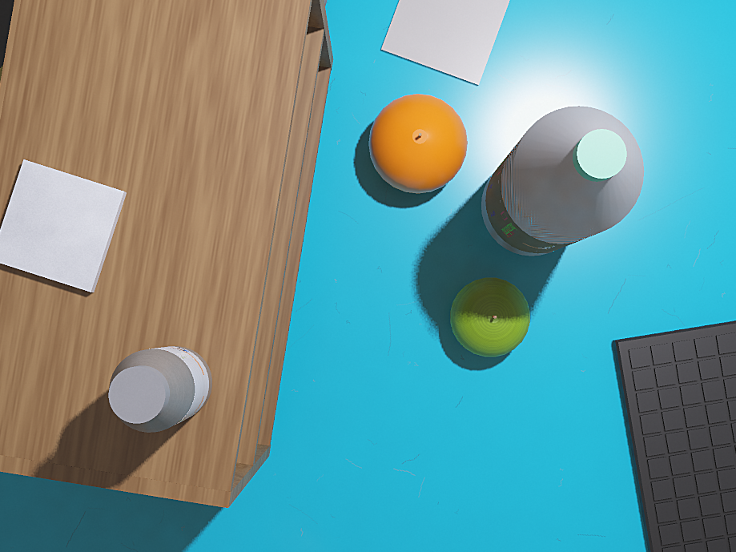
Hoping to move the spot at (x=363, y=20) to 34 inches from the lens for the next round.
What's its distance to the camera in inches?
The depth is 39.6 inches.
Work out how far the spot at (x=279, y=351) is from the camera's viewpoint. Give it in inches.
It's roughly 38.8 inches from the lens.
